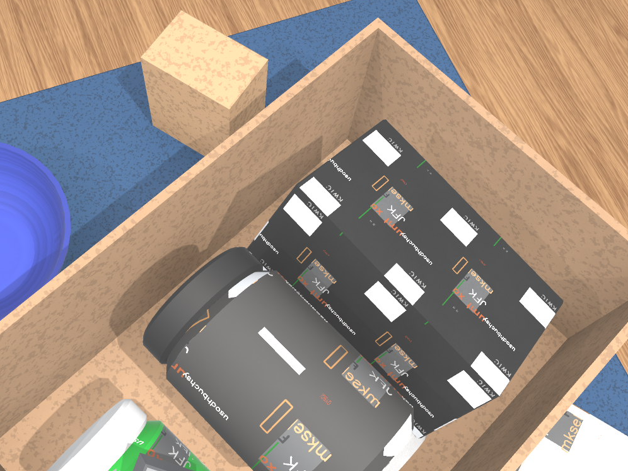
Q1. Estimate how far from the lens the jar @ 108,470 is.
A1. 13.1 inches

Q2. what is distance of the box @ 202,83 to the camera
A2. 17 inches

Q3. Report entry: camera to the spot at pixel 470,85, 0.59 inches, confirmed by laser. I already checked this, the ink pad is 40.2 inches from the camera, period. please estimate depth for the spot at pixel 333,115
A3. 17.8 inches

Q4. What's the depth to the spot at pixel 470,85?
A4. Roughly 60.3 inches. The 0.59 inches figure must have the wrong number or unit.

